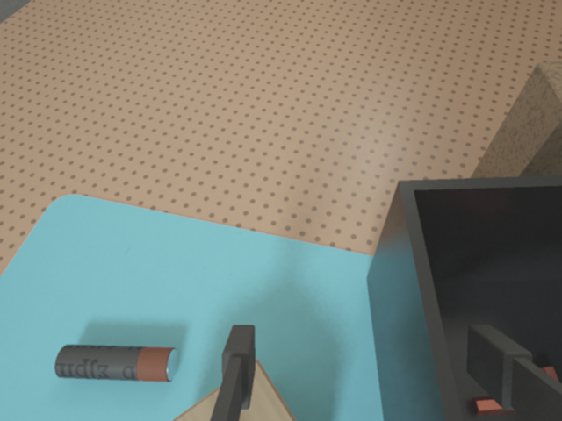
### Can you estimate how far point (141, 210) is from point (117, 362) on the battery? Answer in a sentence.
I'd say 89 millimeters.

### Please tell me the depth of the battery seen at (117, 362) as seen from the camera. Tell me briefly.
Roughly 166 millimeters from the viewpoint.

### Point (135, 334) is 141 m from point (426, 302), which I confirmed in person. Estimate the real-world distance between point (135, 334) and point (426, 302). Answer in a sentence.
Roughly 141 millimeters. The 141 m figure must have the wrong number or unit.

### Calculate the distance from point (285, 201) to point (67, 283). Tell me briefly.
Looks like 124 millimeters.

